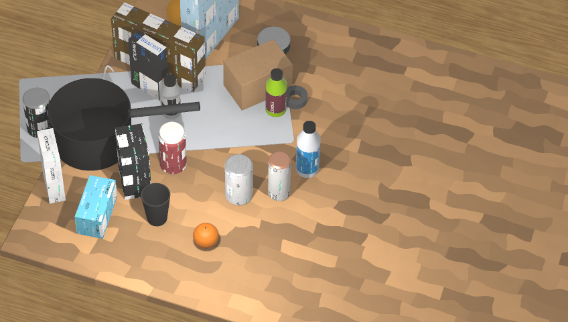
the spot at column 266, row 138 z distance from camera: 13.9 ft.
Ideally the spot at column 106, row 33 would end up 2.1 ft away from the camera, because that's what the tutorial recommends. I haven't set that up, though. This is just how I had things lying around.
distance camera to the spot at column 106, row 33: 17.7 ft.
